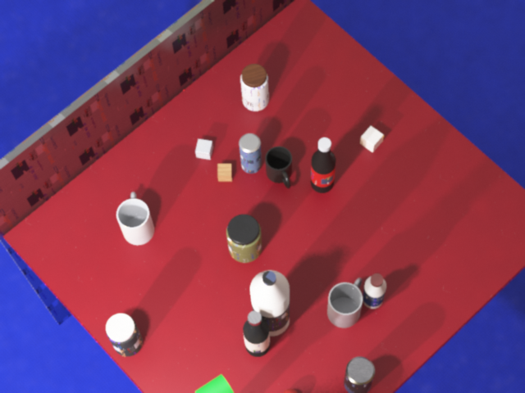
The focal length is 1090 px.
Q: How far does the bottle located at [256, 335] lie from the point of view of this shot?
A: Around 2.49 metres.
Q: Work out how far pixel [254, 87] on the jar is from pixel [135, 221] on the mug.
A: Around 0.46 metres.
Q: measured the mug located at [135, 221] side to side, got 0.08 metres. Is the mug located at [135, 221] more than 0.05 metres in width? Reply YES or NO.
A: YES.
